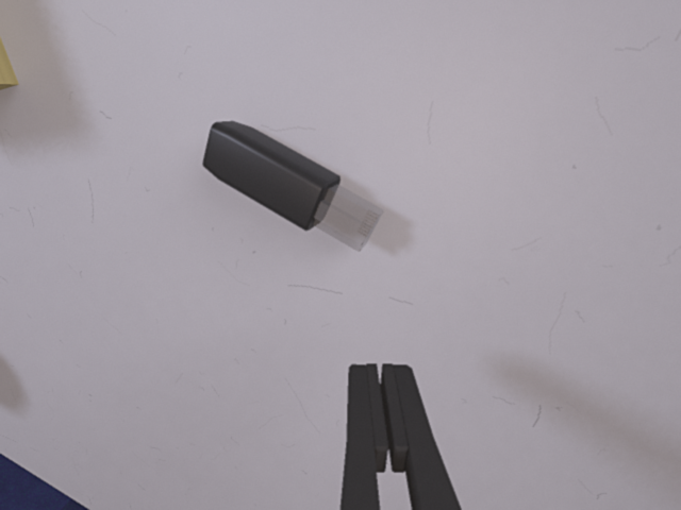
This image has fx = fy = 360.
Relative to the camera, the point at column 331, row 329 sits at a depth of 12 centimetres.
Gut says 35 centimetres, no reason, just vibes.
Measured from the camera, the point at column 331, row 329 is 12 centimetres away.
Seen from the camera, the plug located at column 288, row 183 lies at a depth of 9 centimetres.
